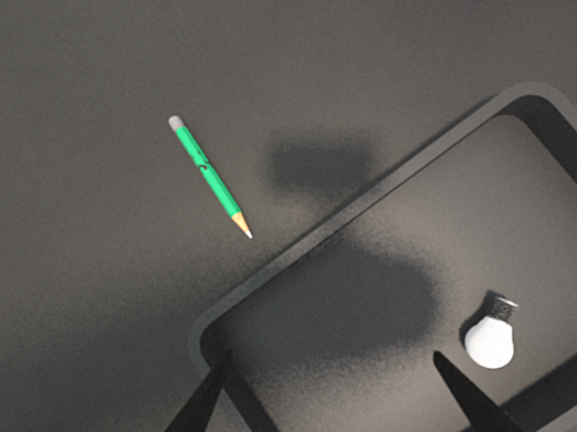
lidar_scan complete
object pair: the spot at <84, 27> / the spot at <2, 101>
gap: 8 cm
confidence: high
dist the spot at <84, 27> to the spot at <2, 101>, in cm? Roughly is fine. 8 cm
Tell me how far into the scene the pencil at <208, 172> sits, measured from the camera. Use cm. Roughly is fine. about 21 cm
